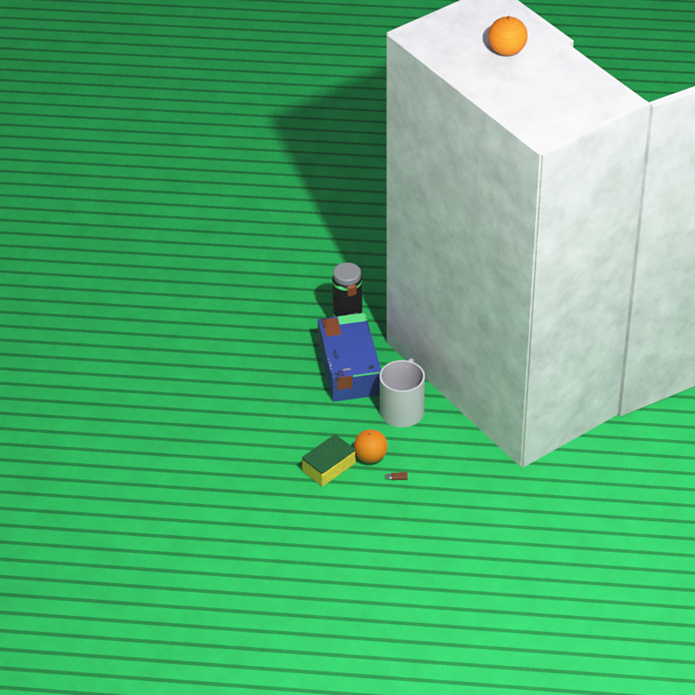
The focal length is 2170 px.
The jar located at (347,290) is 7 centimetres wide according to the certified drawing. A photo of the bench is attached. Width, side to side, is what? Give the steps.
Actual span = 7.0 cm (from the question)
So the width is 7.0 cm.
